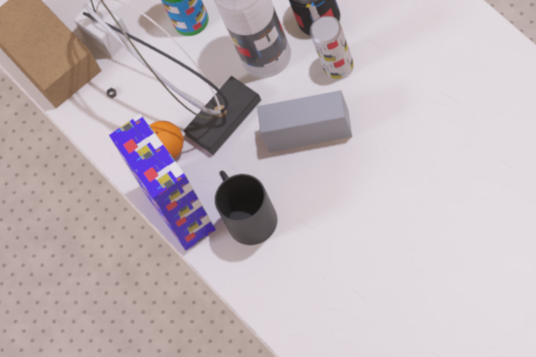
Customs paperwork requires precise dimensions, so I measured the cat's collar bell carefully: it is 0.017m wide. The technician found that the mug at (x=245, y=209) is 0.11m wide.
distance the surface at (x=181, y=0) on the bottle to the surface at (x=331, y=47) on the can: 0.36m.
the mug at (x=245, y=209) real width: 0.11m.
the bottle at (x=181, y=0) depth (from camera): 4.5m.
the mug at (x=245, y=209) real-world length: 0.16m.
